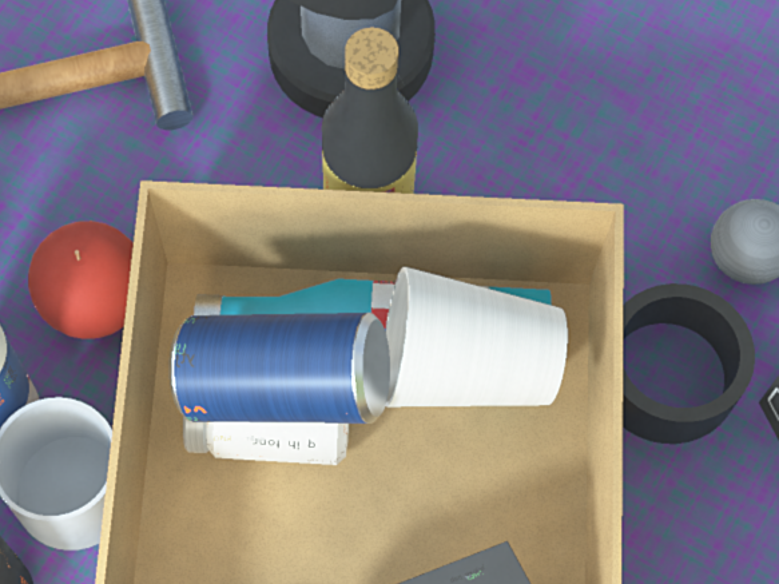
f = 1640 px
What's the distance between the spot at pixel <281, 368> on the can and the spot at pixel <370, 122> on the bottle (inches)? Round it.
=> 6 inches
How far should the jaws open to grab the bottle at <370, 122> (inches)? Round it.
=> 2 inches
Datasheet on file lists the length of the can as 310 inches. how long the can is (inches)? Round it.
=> About 5 inches, going by the photo. Is 310 inches a typo?
